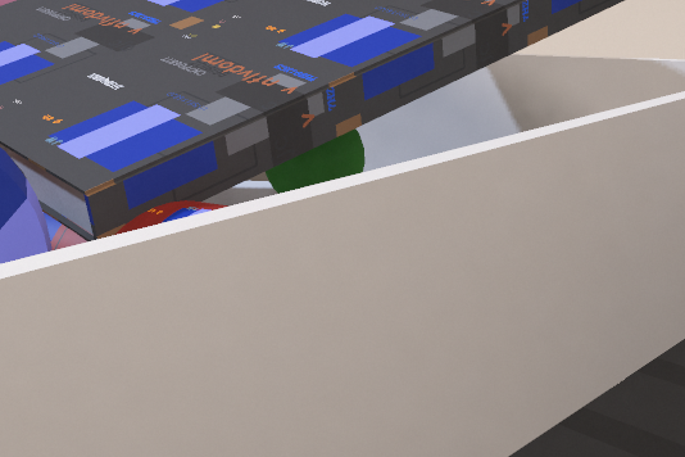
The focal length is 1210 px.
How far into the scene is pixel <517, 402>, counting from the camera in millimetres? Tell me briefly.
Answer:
290 millimeters, roughly.
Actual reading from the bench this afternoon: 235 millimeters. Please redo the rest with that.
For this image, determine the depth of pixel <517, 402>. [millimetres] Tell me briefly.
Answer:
The depth is 235 millimeters.
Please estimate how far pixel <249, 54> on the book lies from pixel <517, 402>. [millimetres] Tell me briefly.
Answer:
It comes to 107 millimeters.
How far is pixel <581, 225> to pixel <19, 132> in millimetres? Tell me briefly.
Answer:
122 millimeters
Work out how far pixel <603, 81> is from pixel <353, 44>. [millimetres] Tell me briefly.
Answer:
It comes to 141 millimeters.
